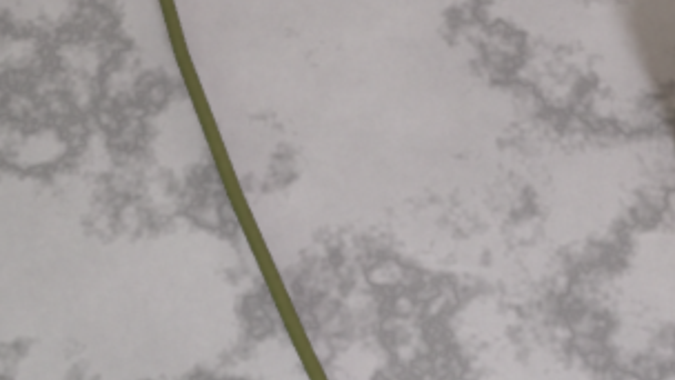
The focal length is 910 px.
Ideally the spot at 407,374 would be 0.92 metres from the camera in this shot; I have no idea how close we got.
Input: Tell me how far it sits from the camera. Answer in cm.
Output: 35.4 centimeters.
